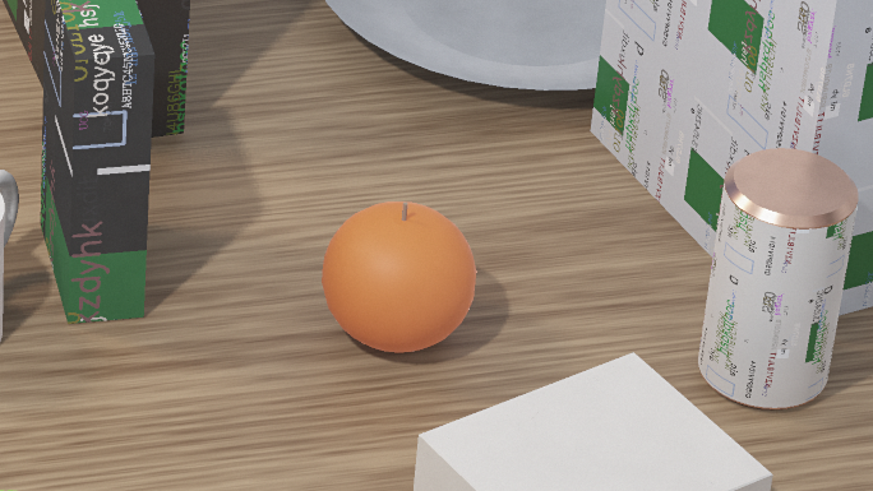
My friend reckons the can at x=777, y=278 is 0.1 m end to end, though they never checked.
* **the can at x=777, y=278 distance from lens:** 1.83 m
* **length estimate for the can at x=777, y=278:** 0.13 m
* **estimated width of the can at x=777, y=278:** 0.07 m
